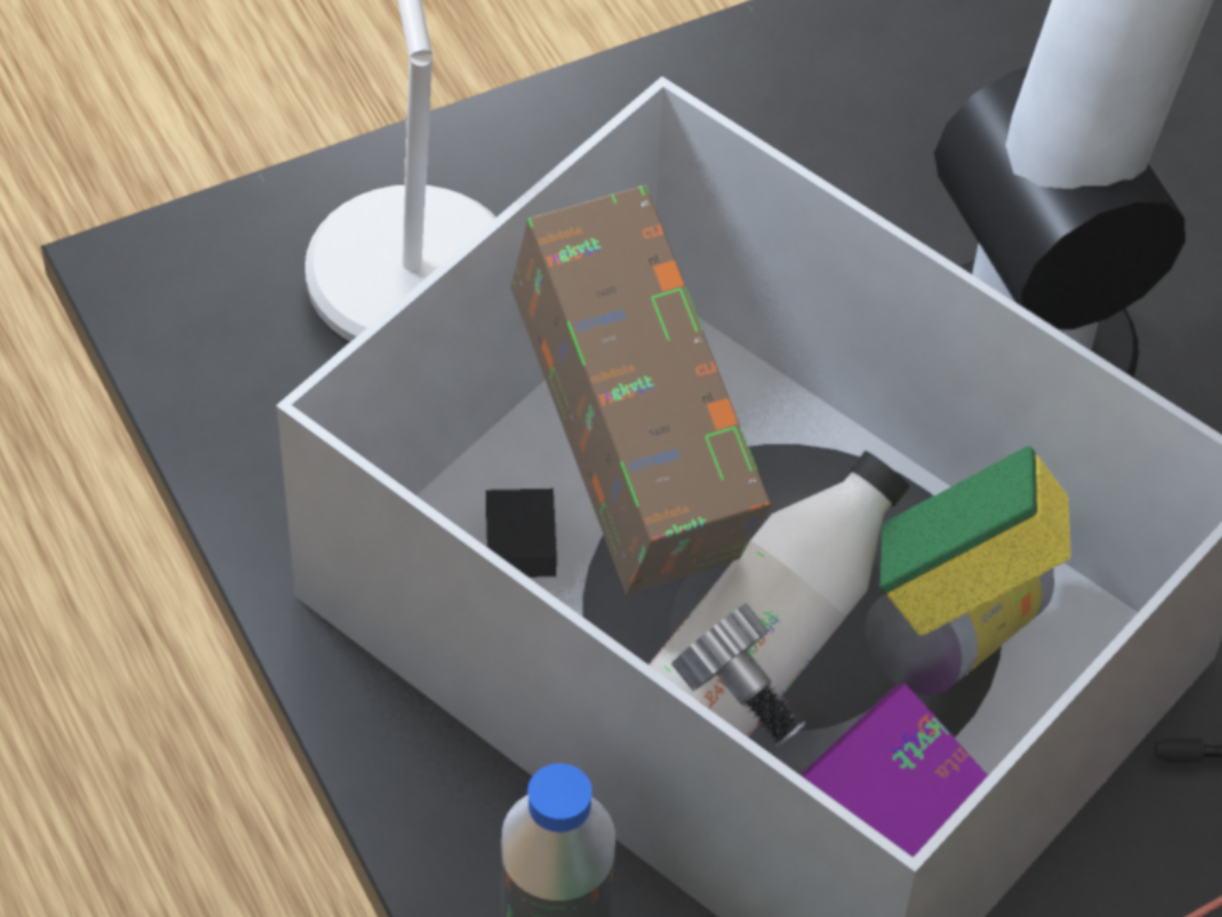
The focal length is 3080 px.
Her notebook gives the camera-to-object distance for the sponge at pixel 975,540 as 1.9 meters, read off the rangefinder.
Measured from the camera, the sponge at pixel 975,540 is 1.9 meters away.
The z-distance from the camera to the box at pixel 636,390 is 1.9 meters.
